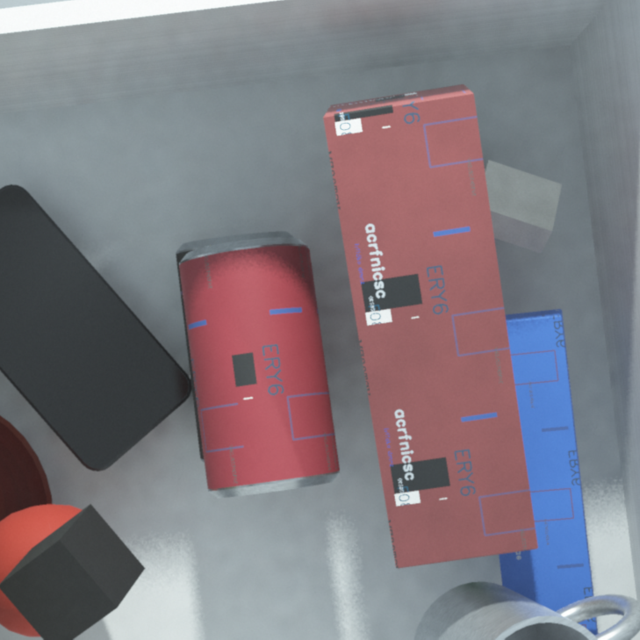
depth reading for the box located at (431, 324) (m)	0.667
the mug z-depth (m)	0.682
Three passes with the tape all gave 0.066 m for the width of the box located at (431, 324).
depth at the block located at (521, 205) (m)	0.779
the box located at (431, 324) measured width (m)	0.066
